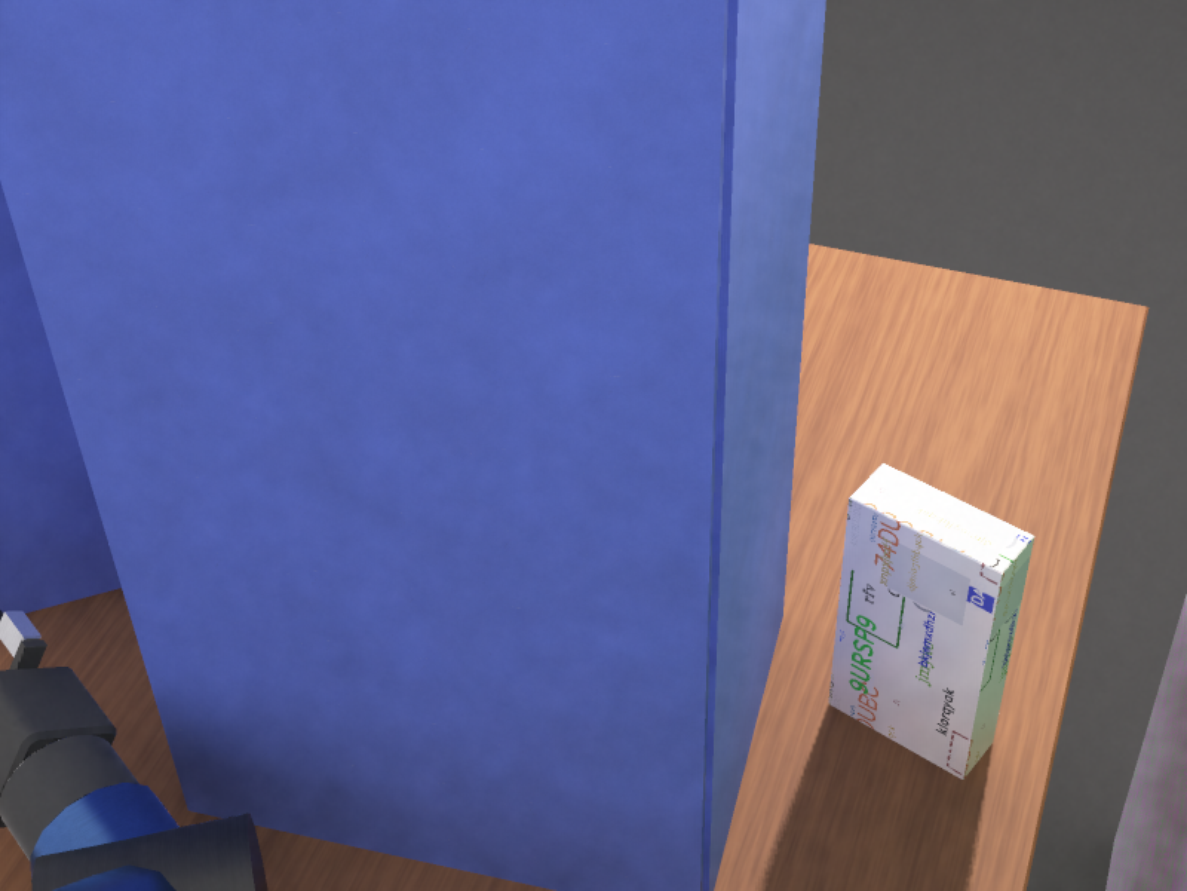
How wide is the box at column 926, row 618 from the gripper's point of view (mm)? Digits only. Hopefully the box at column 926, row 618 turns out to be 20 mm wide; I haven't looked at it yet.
101
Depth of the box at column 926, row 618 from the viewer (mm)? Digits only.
993
